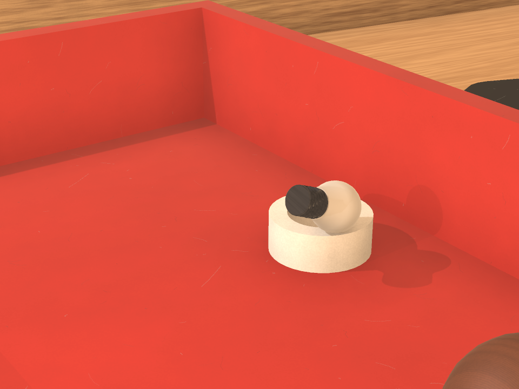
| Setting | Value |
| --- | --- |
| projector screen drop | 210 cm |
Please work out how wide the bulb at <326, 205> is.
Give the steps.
Distance ≈ 44.0 cm
Edge pixels: (314, 223), (335, 180)
Apparent size = √((335 - 314)² + (223 - 180)²) = 48 px
Focal length ≈ 1000 px
True size = distance · apparent size / focal length = 44.0 · 48 / 1000 = 2.1 cm
